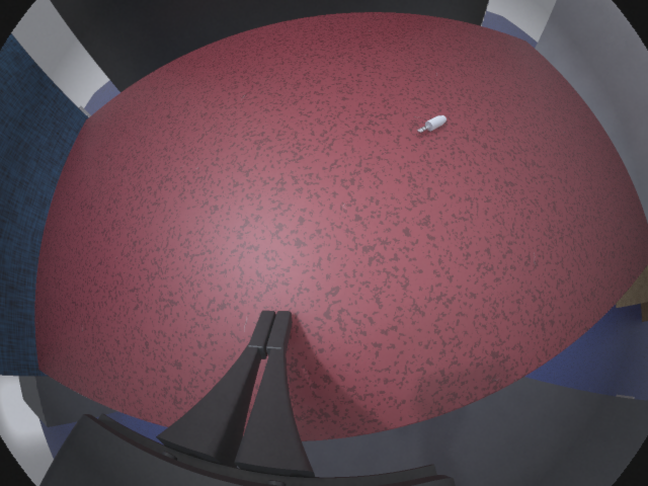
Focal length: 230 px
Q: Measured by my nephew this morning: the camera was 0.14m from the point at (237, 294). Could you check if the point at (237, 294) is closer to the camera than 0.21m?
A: yes
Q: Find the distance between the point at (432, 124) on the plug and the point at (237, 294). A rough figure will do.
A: 0.19m
